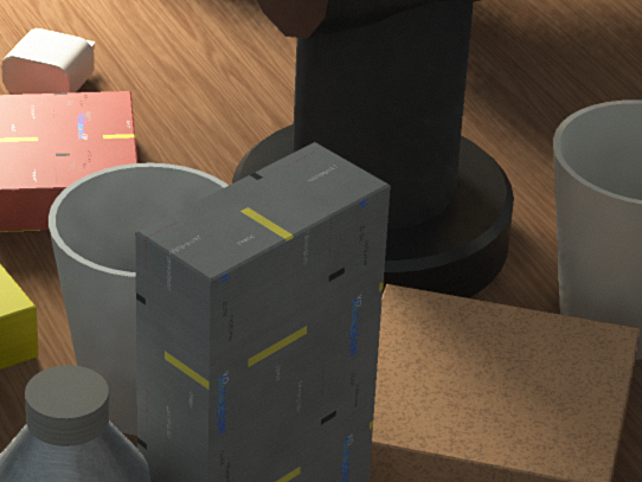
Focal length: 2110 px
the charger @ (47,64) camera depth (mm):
1159
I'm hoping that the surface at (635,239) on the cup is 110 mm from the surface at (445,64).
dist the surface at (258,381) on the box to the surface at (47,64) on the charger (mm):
418
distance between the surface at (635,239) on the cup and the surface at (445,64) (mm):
120
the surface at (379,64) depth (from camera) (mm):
972
